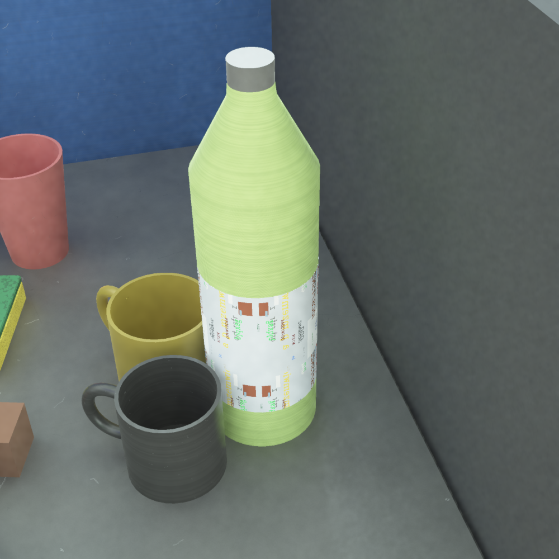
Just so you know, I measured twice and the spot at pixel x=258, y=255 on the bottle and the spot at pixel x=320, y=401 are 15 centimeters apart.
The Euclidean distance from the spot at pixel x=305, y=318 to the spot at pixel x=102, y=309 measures 16 centimeters.
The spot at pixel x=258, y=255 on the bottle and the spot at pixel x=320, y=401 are 15 centimeters apart.
